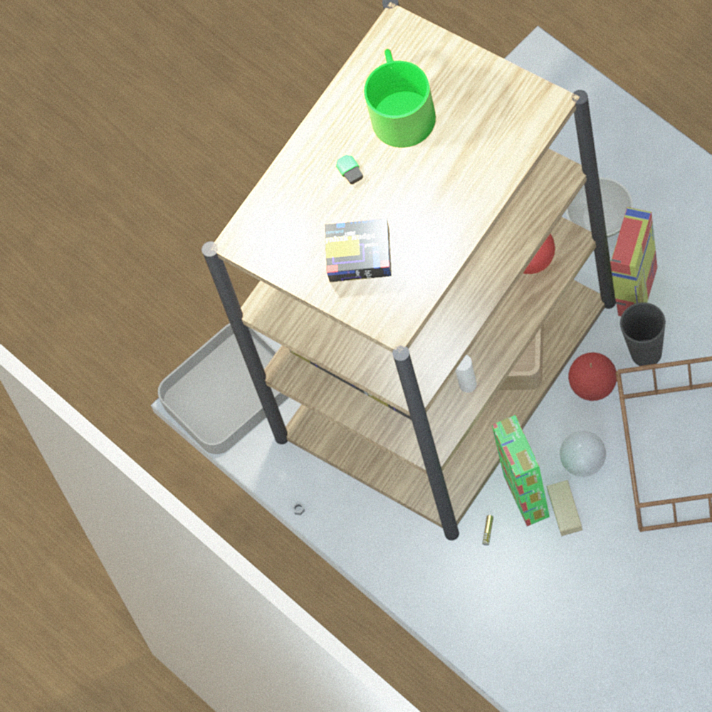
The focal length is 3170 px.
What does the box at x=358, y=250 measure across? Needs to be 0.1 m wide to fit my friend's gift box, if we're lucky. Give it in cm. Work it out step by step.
Distance ≈ 404.4 cm
Opposite edges: (326, 253), (390, 247)
Apparent size = √((390 - 326)² + (253 - 247)²) = 64 px
Actual size = distance · apparent size / focal length = 404.4 · 64 / 3170 = 8.2 cm
